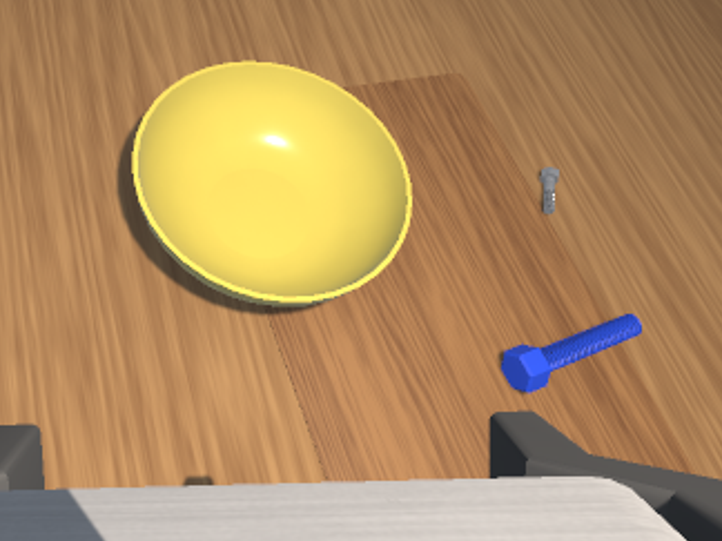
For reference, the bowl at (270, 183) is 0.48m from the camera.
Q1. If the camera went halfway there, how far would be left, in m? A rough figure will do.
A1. 0.24m

